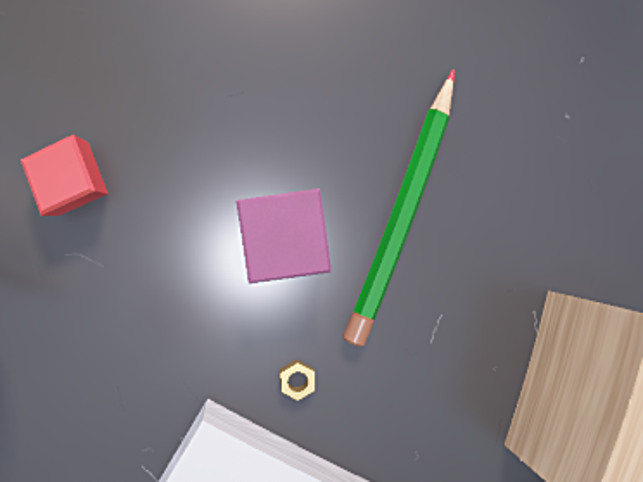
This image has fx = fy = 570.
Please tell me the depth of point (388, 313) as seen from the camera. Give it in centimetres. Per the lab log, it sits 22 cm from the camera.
22 cm
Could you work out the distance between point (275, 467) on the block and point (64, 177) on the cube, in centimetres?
Around 12.7 cm
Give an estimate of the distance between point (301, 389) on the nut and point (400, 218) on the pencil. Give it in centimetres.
Around 7.4 cm
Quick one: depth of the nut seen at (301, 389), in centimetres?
Around 21.2 cm
